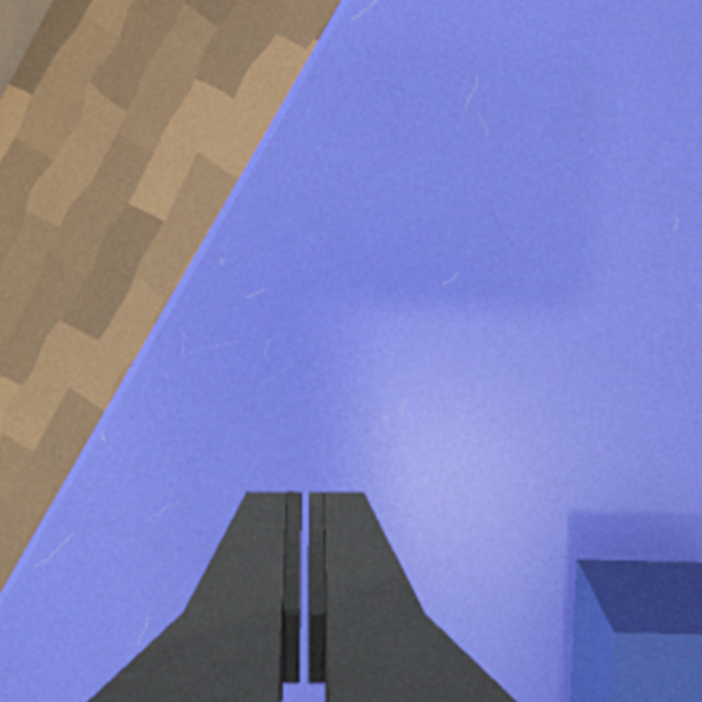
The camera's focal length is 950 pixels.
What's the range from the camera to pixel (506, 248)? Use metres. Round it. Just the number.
0.24
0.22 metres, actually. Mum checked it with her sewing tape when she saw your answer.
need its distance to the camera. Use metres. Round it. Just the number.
0.22
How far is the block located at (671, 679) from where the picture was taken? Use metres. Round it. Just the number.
0.21
